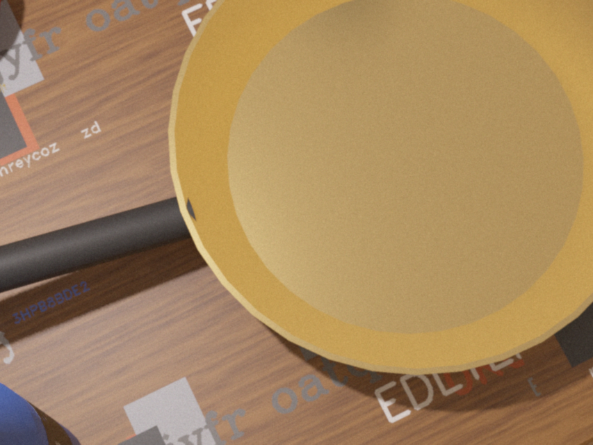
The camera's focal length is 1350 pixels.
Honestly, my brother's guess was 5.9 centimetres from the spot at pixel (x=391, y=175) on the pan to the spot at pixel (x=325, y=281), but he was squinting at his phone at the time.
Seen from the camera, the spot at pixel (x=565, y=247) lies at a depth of 69.1 centimetres.
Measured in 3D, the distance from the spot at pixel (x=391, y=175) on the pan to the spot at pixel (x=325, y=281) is 6.6 centimetres.
